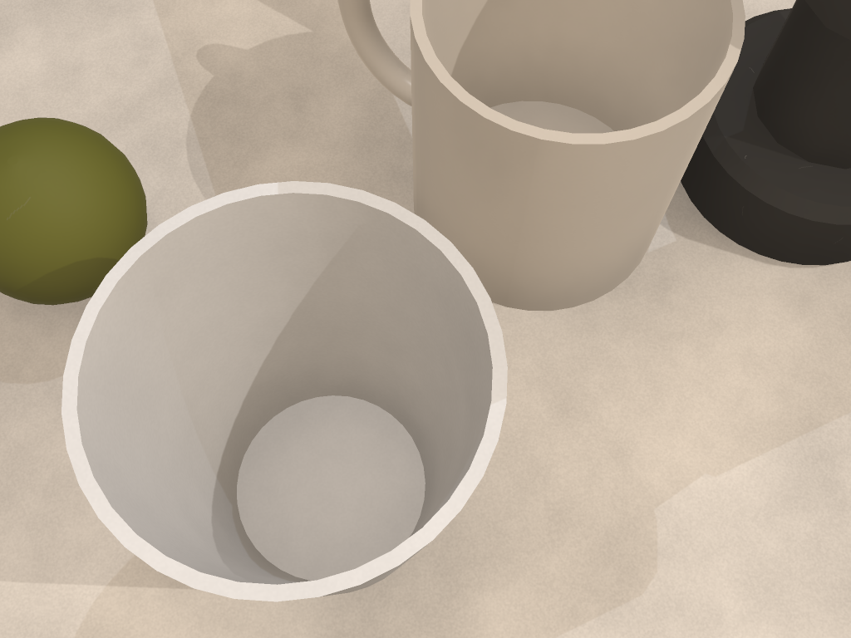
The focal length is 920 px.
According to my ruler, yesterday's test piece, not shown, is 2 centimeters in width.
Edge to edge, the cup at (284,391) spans 9 centimeters.
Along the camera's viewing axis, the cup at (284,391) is 27 centimeters out.
